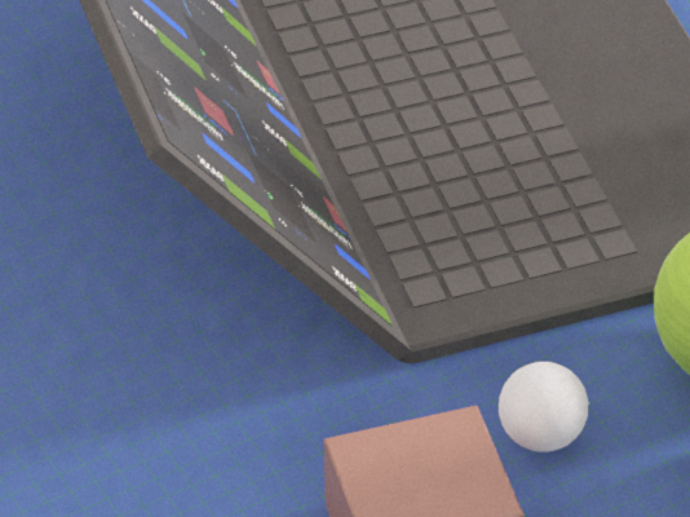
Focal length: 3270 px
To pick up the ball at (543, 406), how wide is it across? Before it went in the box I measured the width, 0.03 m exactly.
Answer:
0.03 m, going by the figure you gave.
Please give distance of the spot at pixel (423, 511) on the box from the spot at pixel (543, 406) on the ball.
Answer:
0.07 m
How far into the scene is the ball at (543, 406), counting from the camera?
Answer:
The camera is 1.11 m from the ball at (543, 406).
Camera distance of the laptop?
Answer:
It's 1.25 m away.
